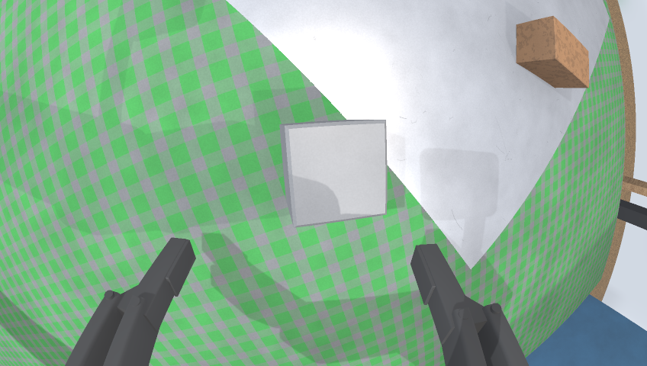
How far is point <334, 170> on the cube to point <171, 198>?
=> 9.3 centimeters
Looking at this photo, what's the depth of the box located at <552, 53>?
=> 12.3 centimeters
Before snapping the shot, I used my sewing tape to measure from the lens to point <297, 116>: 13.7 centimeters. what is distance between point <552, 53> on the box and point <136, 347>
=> 27.4 centimeters
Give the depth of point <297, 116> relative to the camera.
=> 13.7 centimeters
